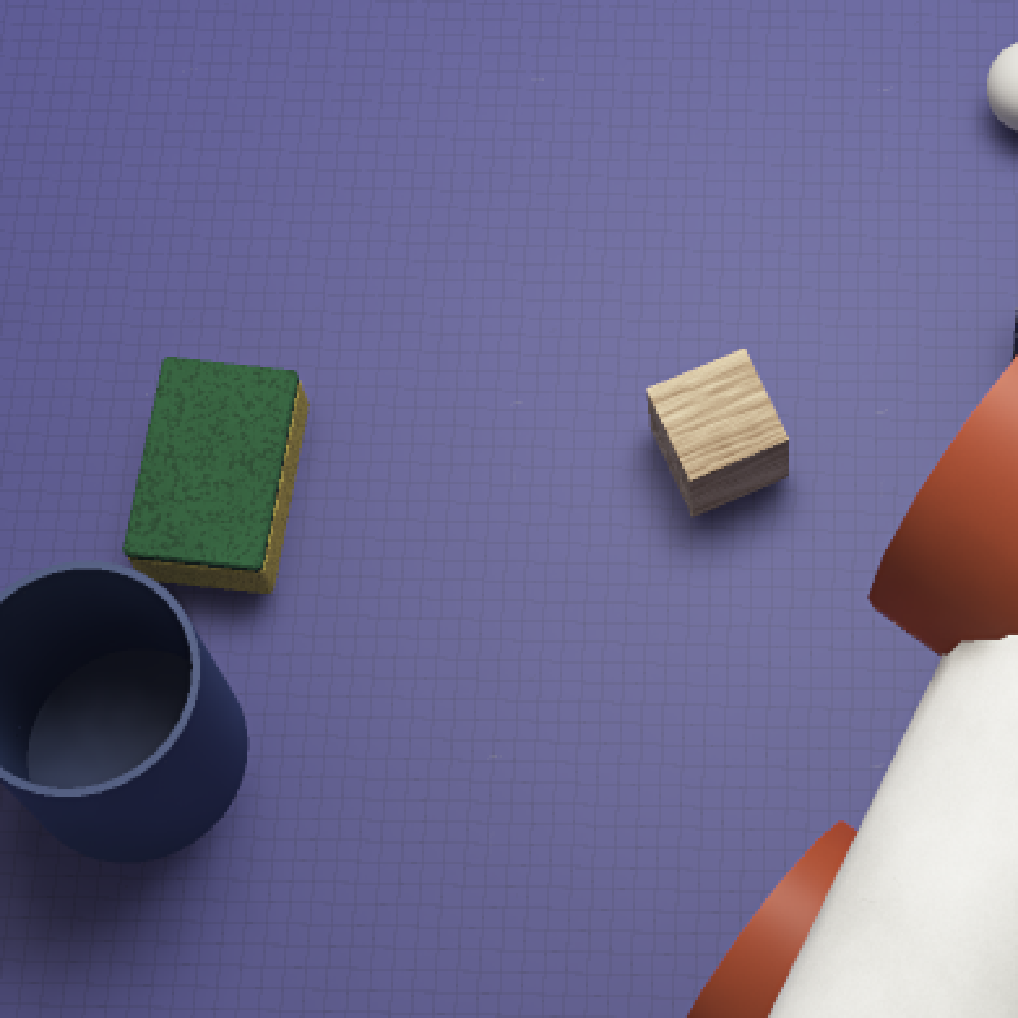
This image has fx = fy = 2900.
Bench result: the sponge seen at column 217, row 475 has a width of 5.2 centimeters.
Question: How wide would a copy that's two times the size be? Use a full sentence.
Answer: That would be 10.4 centimeters.

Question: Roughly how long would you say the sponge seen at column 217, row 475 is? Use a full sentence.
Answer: The overall length of the sponge seen at column 217, row 475 works out to 7.7 centimeters.

